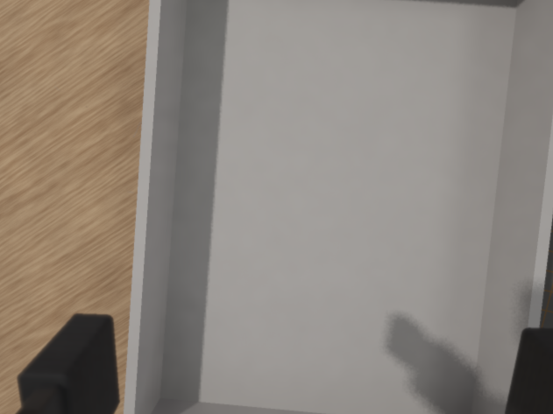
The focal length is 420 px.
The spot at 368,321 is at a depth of 28.3 cm.
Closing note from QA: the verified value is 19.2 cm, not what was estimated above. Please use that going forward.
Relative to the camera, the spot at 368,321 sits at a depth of 19.2 cm.
